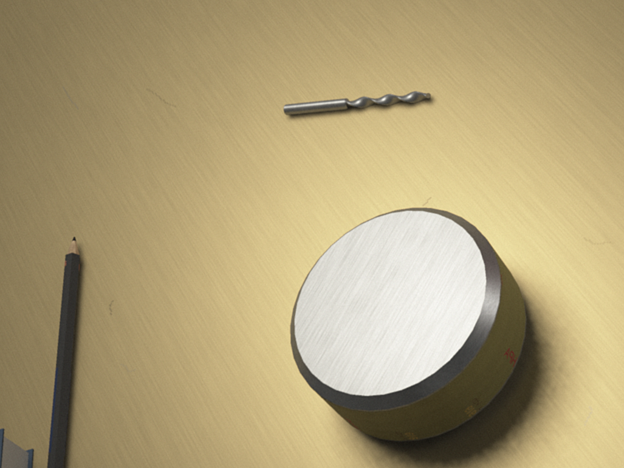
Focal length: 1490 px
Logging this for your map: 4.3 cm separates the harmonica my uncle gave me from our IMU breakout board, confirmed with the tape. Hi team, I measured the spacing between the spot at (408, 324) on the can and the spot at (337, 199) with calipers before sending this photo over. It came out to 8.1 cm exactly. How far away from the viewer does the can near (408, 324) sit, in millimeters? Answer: About 399 mm
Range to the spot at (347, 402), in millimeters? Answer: About 398 mm
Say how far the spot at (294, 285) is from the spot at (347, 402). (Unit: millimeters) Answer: About 70 mm
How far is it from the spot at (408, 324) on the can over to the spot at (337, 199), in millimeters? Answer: 81 mm
